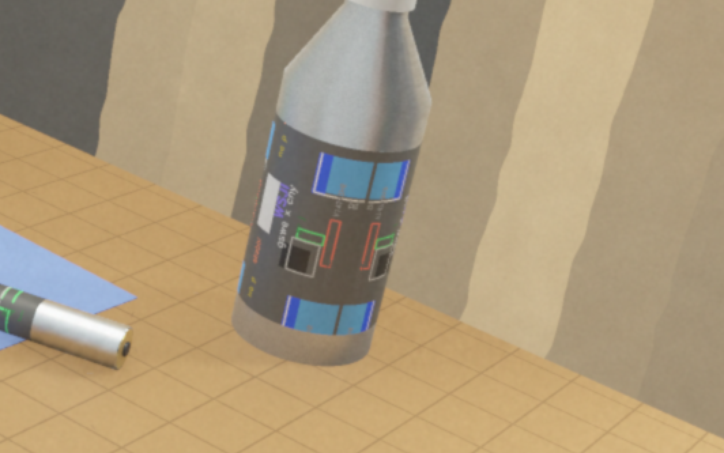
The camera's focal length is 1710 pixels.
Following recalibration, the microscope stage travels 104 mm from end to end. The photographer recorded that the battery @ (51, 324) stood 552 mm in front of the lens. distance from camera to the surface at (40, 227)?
648 mm

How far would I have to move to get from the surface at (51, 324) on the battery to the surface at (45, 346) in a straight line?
10 mm

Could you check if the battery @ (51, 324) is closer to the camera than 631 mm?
yes

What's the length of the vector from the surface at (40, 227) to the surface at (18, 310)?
99 mm

